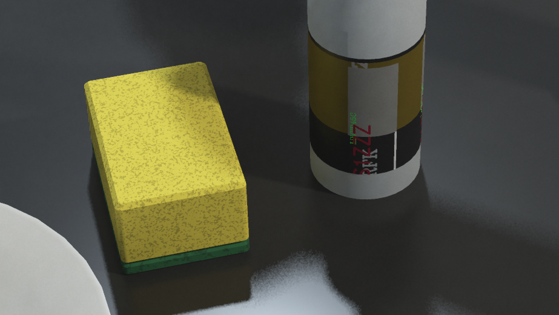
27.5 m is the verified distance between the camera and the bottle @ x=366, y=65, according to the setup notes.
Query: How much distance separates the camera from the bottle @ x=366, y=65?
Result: Roughly 27.5 inches. The 27.5 m figure must have the wrong number or unit.
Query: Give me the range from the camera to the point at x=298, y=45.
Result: Roughly 32.8 inches.
